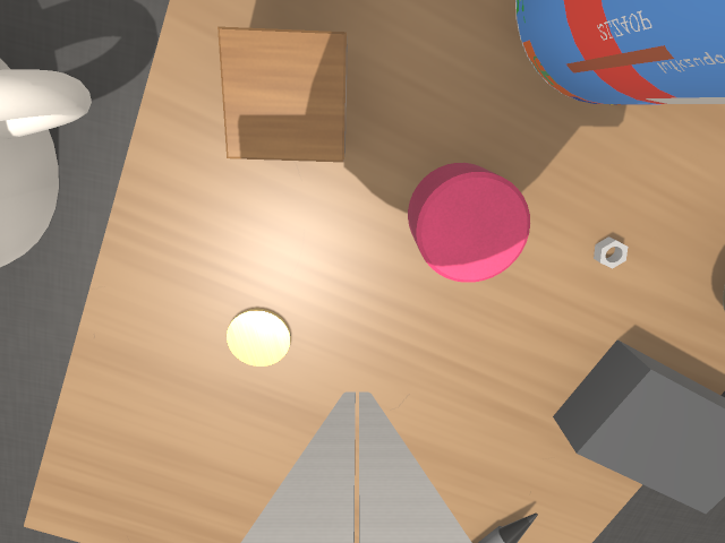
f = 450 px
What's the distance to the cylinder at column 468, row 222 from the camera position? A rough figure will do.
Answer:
14 centimeters
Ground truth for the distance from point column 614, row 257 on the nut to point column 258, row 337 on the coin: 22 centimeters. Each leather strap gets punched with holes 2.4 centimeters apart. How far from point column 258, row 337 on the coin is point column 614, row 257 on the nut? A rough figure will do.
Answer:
22 centimeters
